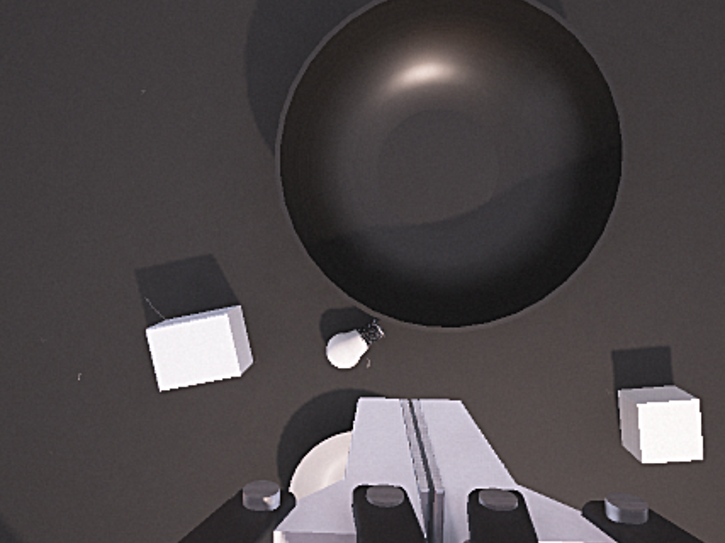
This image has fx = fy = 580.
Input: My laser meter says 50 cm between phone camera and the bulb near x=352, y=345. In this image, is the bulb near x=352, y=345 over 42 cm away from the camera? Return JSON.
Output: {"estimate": true}
